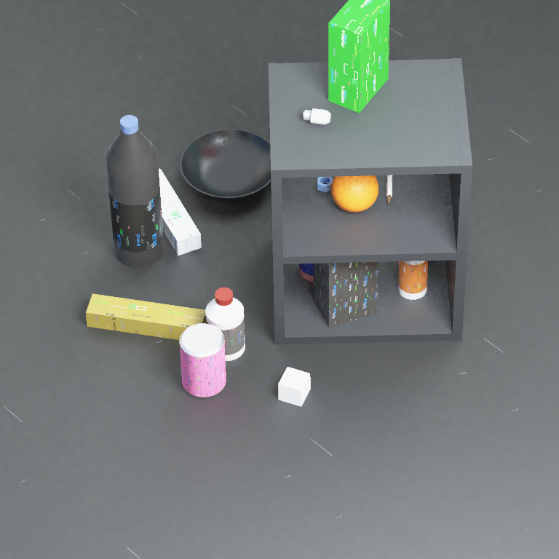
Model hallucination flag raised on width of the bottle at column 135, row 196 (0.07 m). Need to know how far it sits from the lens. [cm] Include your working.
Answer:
Real size ≈ 8.6 cm
Endpoints: (109, 193), (159, 189)
Apparent size = √((159 - 109)² + (193 - 189)²) = 50 px
Focal length ≈ 2470 px
Distance = focal length · real size / apparent size = 2470 · 8.6 / 50 = 424.8 cm
